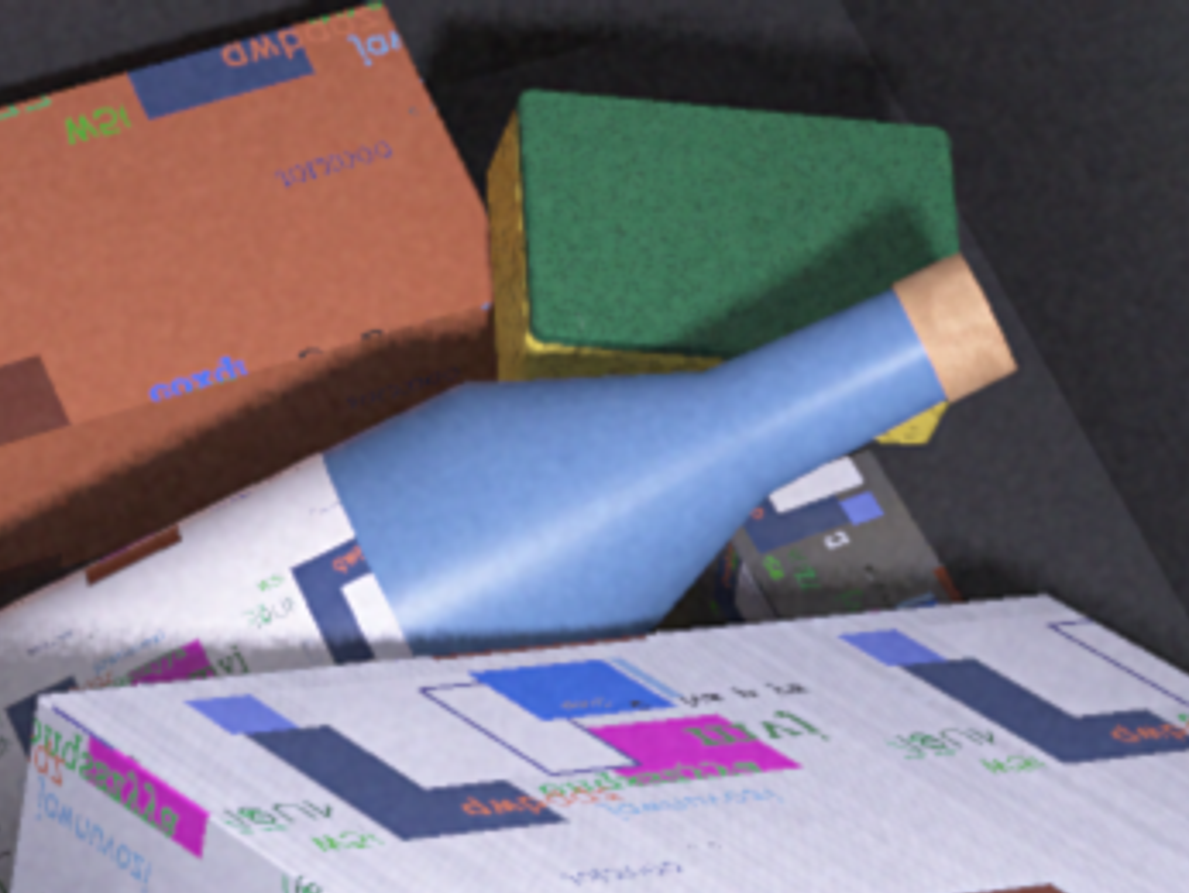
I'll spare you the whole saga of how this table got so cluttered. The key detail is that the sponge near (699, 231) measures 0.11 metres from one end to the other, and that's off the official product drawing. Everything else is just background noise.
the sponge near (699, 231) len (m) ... 0.11
